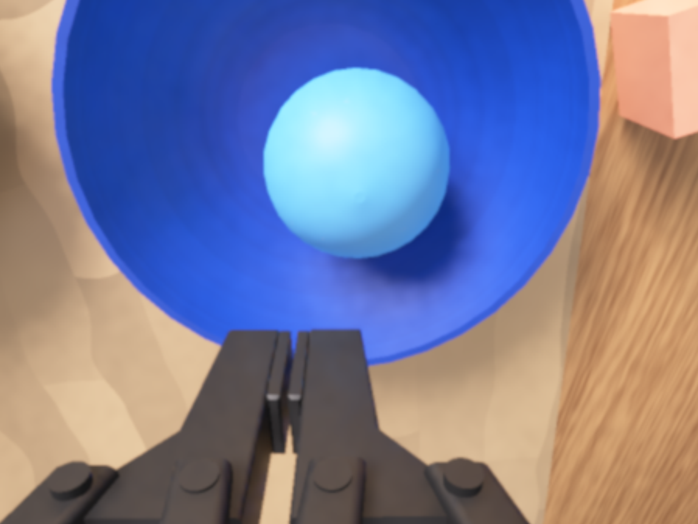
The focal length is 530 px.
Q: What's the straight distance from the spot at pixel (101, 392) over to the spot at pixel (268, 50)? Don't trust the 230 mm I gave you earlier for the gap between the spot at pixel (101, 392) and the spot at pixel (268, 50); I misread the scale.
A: about 171 mm
